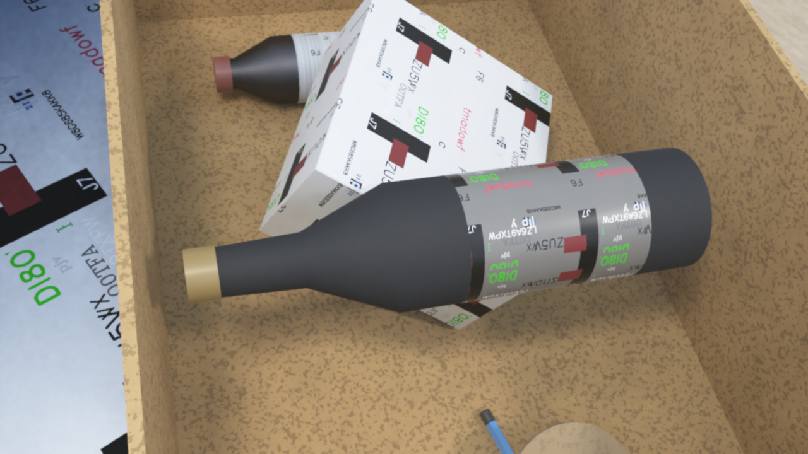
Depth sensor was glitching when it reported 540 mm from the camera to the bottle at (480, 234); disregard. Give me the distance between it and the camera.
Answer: Approximately 439 mm.
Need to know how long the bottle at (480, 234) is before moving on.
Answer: It's about 301 mm long.
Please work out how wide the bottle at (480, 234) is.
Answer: Maybe 74 mm.
